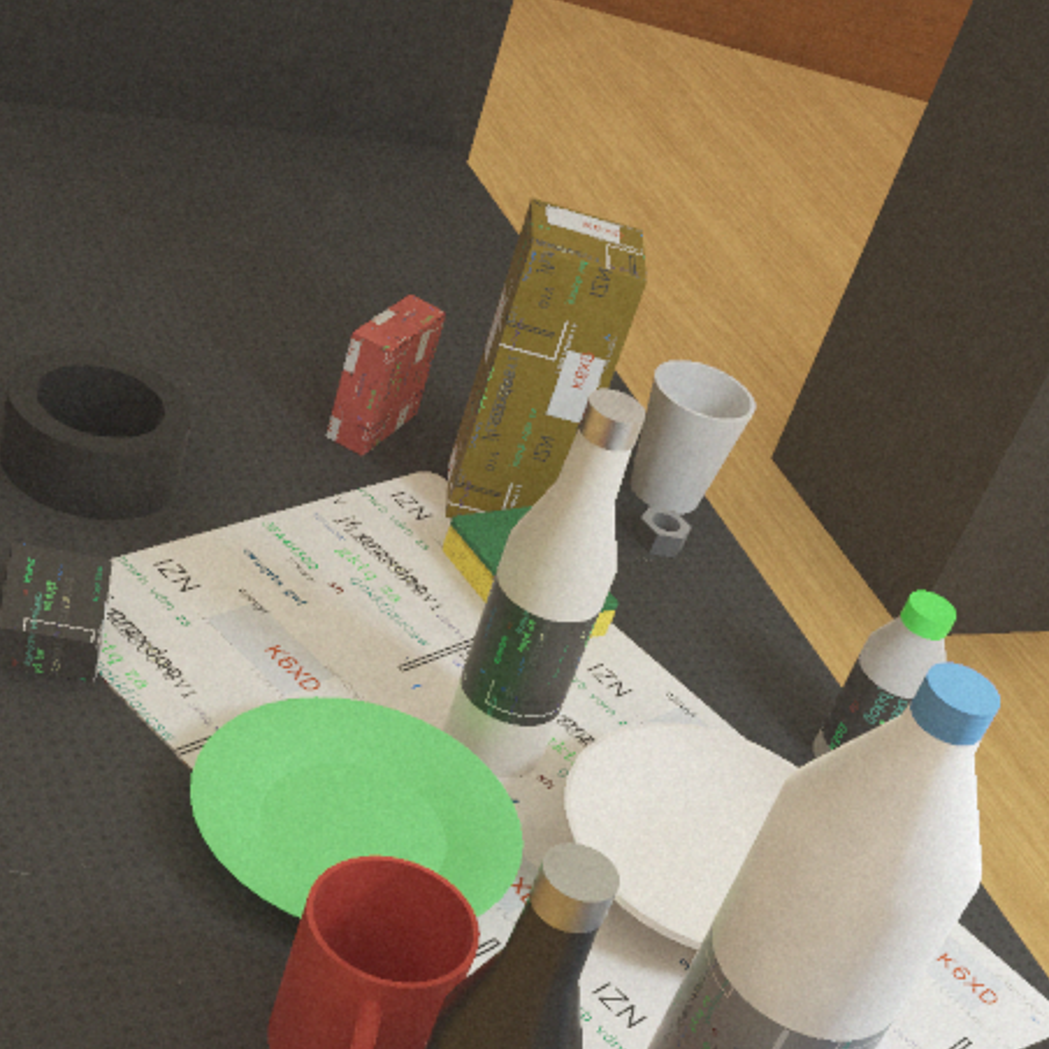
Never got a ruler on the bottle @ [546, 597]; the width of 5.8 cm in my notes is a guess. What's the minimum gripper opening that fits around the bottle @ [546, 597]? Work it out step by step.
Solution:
Depth ≈ 100.9 cm
Opposite edges: (501, 562), (603, 601)
Span in the image = √((603 − 501)² + (601 − 562)²) = 109 px
Focal length ≈ 1910 px
Real span = depth × span in the image ÷ focal length = 100.9 × 109 ÷ 1910 = 5.8 cm
